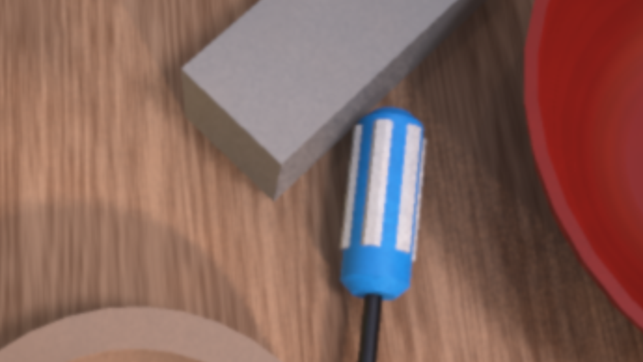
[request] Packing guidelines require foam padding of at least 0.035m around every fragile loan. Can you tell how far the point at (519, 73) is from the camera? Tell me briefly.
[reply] About 0.246m from the camera.
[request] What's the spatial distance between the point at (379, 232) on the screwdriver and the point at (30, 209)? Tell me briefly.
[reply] 0.086m
